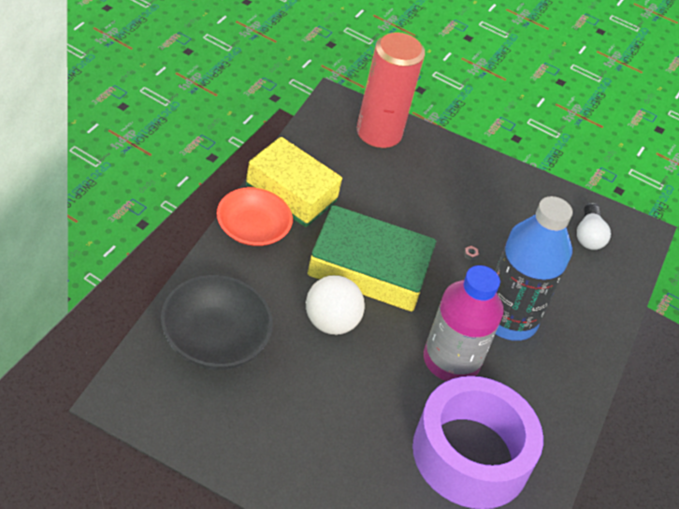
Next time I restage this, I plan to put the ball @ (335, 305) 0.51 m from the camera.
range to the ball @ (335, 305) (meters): 1.15
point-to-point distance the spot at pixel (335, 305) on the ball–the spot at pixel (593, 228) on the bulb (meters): 0.32
